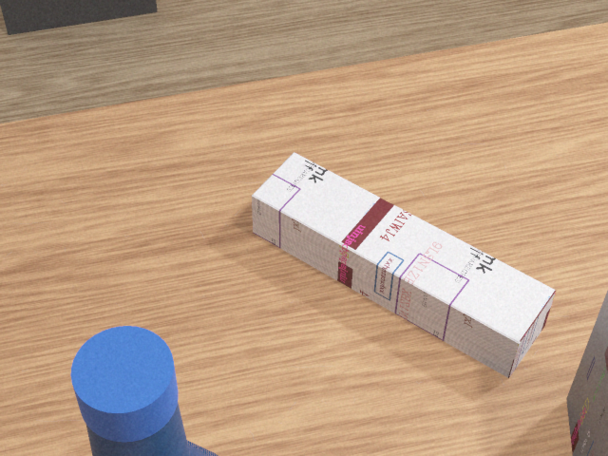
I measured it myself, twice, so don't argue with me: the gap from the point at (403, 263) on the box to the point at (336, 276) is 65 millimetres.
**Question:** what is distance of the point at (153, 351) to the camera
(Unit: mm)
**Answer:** The point at (153, 351) is at a depth of 388 millimetres.

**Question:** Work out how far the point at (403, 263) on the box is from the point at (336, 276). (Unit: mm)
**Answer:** A string stretched from the point at (403, 263) on the box to the point at (336, 276) would measure 65 millimetres.

